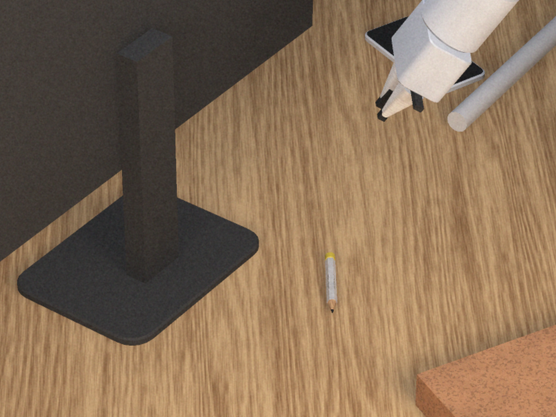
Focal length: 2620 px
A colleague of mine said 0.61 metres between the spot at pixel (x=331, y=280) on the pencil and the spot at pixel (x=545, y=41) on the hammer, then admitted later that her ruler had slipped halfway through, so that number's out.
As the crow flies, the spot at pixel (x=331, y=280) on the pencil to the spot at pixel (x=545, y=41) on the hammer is 0.49 metres.
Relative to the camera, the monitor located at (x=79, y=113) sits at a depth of 2.5 metres.
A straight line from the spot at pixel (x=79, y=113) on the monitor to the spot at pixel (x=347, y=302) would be 0.36 metres long.
